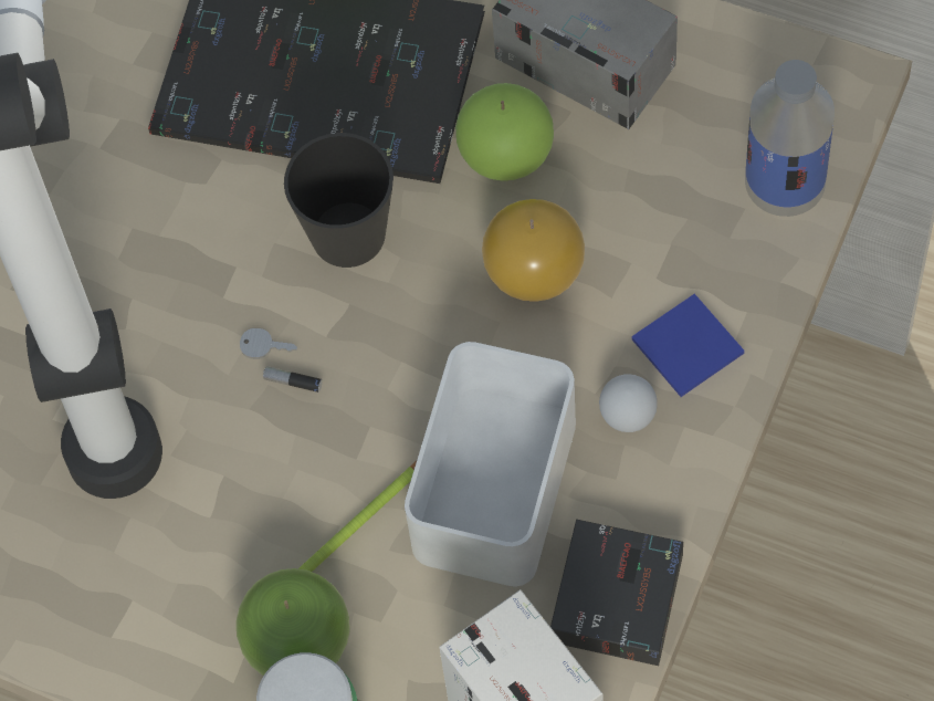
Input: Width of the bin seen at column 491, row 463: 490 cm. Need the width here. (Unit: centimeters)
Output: 490 cm can't be right. It looks like about 10 cm.
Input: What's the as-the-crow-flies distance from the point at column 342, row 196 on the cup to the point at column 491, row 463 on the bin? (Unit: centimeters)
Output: 25 cm
